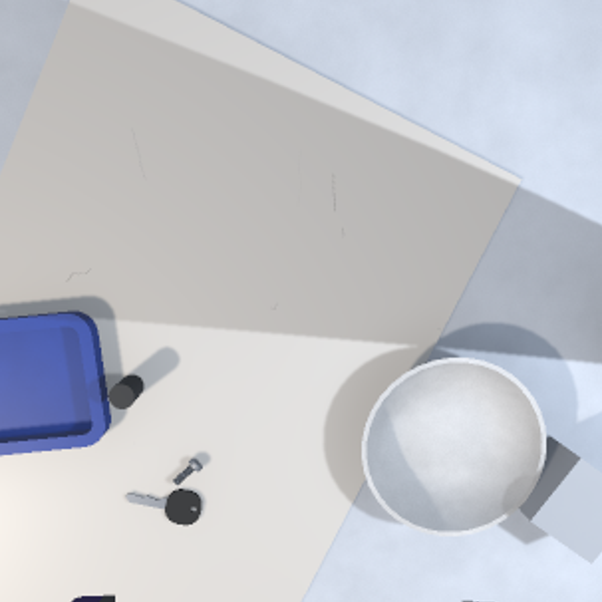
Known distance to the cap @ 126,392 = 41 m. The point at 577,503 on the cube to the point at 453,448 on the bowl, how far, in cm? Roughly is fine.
Approximately 8 cm
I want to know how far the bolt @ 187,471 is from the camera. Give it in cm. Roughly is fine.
Approximately 44 cm
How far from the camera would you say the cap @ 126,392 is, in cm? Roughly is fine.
About 41 cm, going by the photo. Is 41 m a typo?
